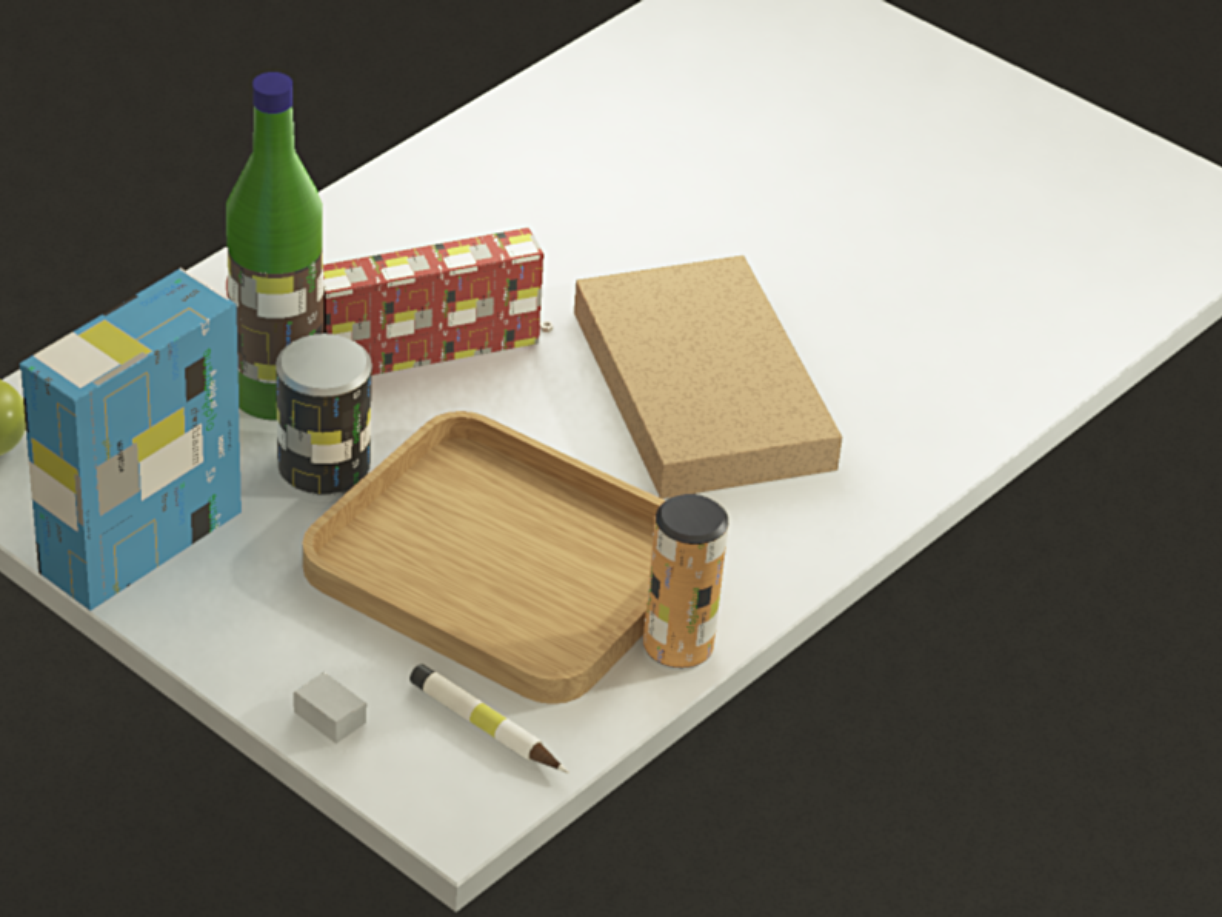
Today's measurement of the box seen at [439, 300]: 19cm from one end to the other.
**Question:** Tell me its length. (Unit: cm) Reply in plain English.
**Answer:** 19cm end to end.

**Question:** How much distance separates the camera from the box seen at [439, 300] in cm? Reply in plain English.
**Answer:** 260cm.

